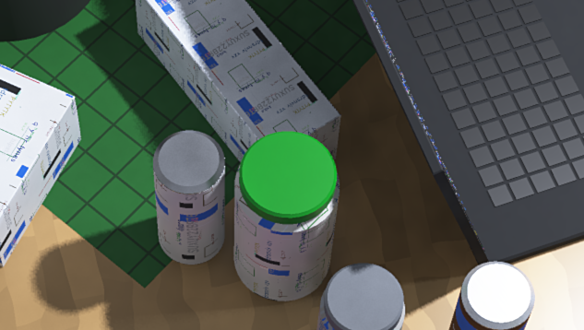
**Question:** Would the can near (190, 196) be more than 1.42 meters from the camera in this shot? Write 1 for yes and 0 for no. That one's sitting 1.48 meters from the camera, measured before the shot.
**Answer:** 1.

